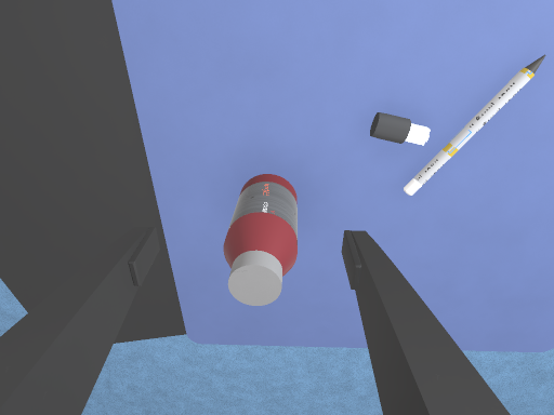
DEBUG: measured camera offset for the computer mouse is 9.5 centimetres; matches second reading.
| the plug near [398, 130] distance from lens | 23 centimetres |
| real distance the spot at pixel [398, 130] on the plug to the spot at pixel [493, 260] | 16 centimetres |
